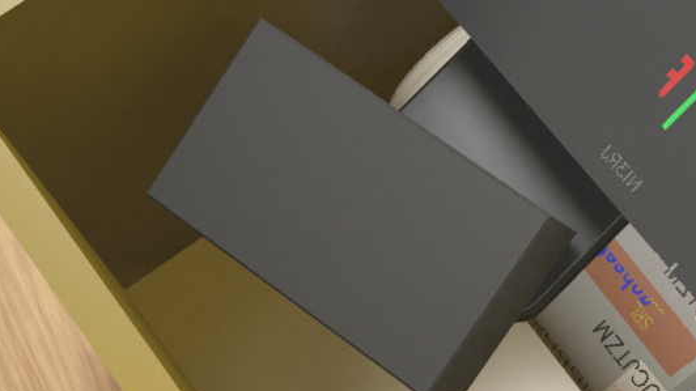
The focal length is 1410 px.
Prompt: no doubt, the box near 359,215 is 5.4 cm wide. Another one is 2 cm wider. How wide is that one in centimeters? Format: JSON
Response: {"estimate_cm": 7.4}

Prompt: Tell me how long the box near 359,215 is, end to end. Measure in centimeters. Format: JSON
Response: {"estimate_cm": 9.9}

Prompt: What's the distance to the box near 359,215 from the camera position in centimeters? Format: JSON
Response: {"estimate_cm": 34.9}

